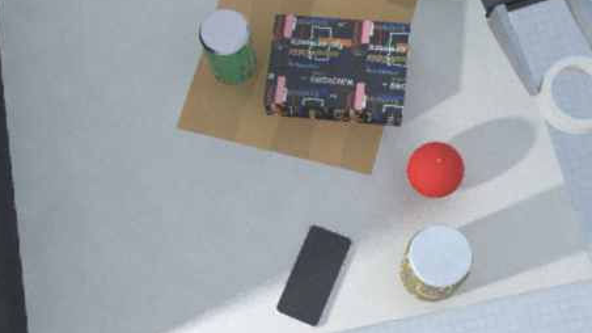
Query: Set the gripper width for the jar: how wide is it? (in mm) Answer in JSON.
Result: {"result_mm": 81}
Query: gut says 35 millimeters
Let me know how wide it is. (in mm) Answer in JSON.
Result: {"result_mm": 81}
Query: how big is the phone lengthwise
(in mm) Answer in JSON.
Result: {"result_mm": 139}
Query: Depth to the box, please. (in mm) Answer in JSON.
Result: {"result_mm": 1135}
